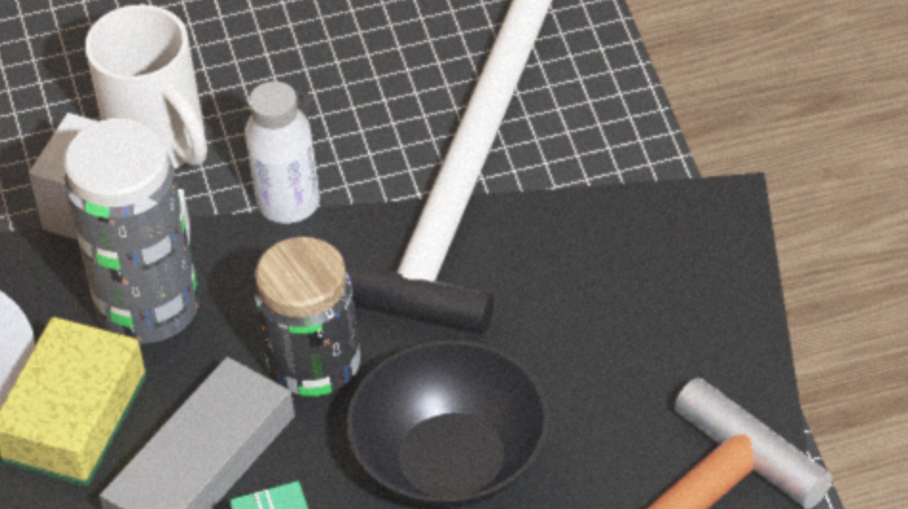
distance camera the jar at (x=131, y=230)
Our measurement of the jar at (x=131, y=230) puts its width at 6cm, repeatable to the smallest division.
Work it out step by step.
Real size = 6.0 cm (as stated)
Edges: (78, 241), (183, 220)
Size in pixels = √((183 − 78)² + (241 − 220)²) = 107 px
Focal length ≈ 3120 px
Distance = focal length × real size / size in pixels = 3120 × 6.0 / 107 = 175.0 cm
